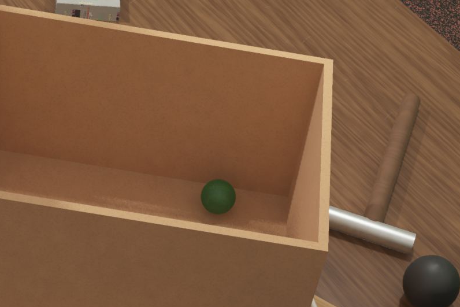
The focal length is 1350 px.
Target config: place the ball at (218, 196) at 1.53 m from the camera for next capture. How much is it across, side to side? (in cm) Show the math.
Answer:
Distance from the camera ~ 162.4 cm
Opposite edges: (206, 184), (230, 208)
Size in the image = sqrt((230 - 206)**2 + (208 - 184)**2) = 34 px
Real size = distance from the camera * size in the image / focal length = 162.4 * 34 / 1350 = 4.1 cm
